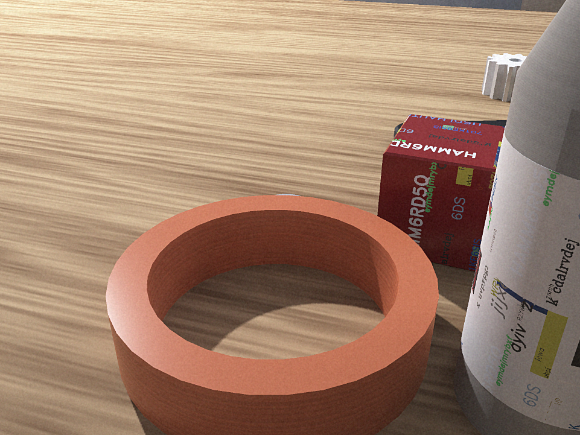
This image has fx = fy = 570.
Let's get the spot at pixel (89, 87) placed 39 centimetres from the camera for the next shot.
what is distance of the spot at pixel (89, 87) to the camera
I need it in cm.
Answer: 41
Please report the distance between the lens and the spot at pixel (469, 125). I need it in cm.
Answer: 22.7
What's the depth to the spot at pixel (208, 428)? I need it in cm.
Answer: 14
